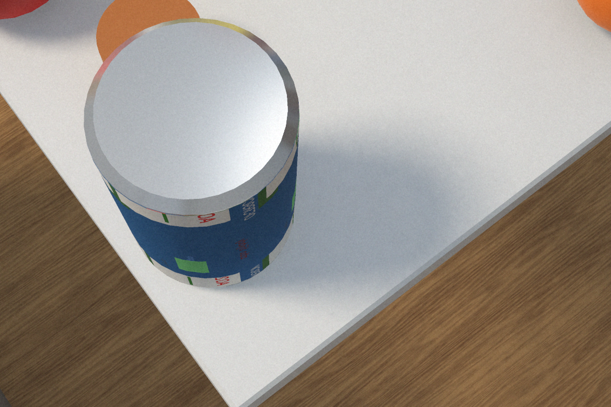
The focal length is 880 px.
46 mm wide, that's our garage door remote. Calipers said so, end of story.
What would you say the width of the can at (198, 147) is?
approximately 72 mm
